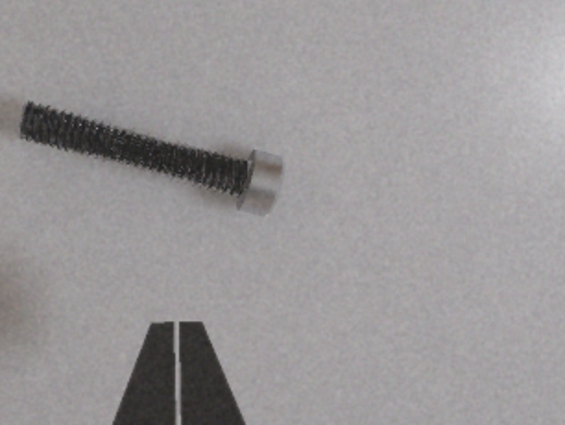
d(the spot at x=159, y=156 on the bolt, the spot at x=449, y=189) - 0.061 metres.
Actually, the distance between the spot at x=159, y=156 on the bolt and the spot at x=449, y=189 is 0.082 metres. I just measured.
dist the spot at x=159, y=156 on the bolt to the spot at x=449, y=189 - 0.082 metres.
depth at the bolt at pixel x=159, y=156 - 0.169 metres.
